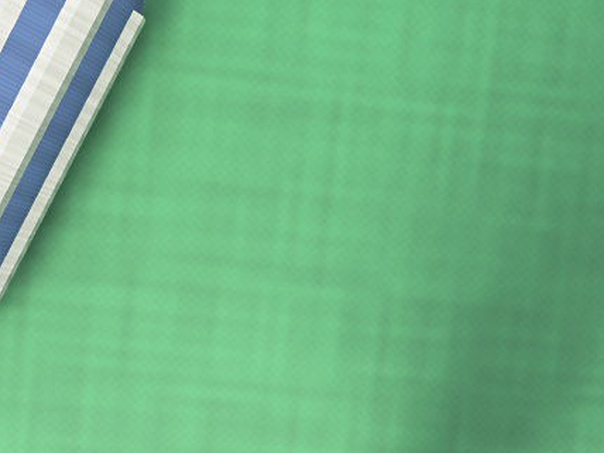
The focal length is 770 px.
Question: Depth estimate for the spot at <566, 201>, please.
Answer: 12.8 cm

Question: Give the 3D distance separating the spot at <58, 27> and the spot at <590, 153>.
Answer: 8.5 cm

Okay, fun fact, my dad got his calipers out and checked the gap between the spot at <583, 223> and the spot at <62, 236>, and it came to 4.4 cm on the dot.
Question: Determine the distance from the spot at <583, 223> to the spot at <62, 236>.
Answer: 4.4 cm

